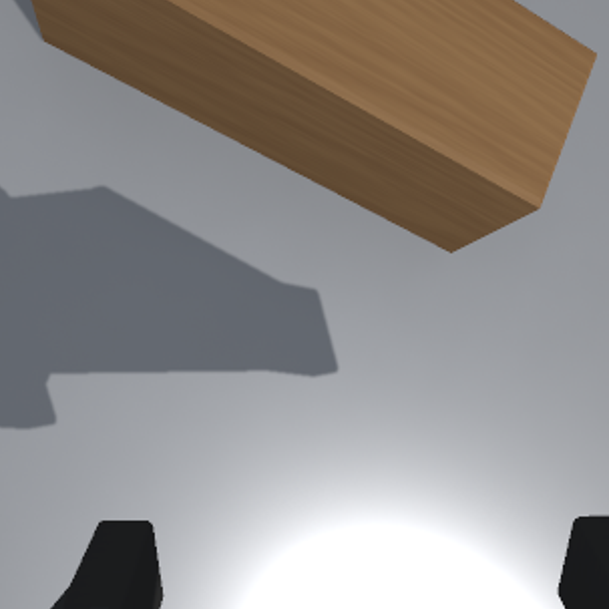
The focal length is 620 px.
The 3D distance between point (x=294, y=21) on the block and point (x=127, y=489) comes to 12.7 cm.
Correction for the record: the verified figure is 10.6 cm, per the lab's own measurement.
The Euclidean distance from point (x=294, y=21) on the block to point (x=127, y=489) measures 10.6 cm.
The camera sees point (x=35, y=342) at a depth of 14.4 cm.
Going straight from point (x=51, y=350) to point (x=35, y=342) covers 0.4 cm.
